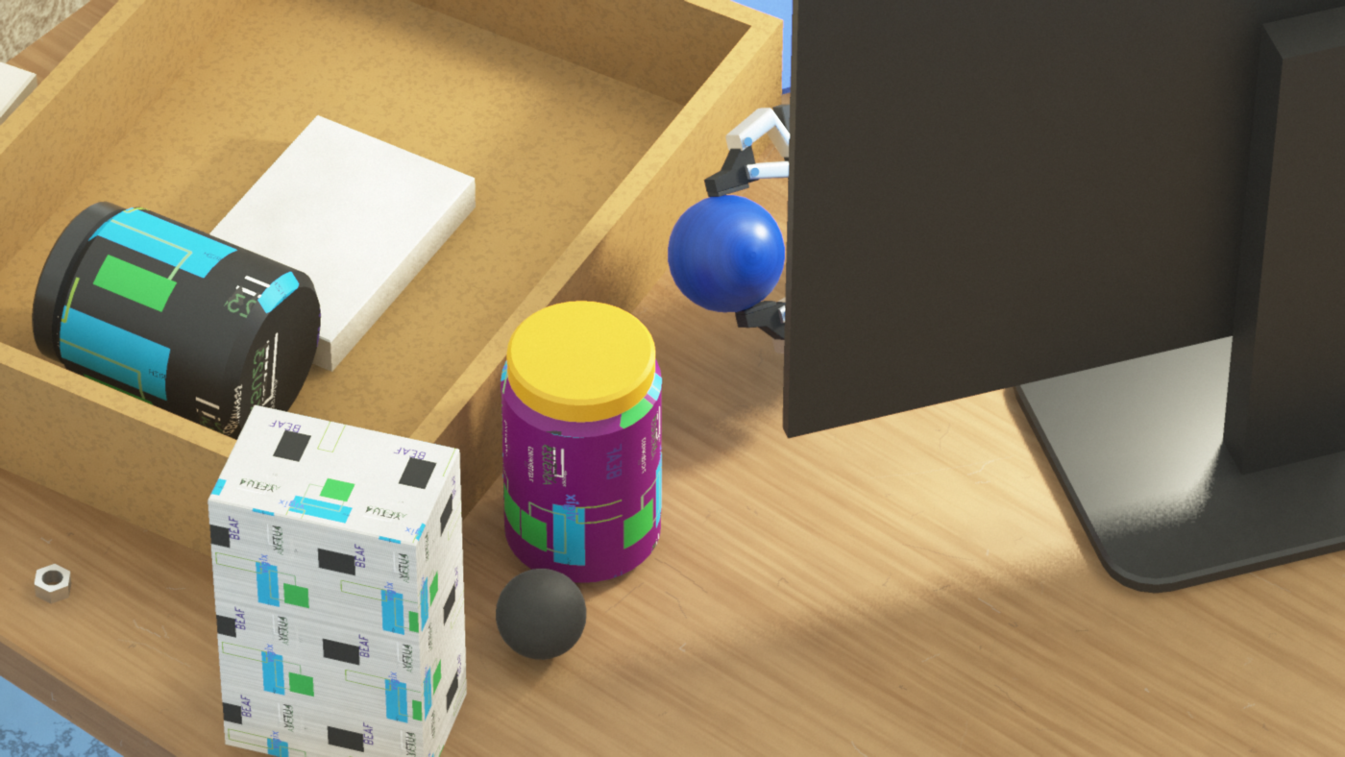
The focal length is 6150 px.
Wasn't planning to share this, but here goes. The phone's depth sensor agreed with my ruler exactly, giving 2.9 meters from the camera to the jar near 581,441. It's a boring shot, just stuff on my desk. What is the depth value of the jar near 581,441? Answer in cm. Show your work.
Depth ≈ 290.0 cm, as given
Answer: 290.0 cm
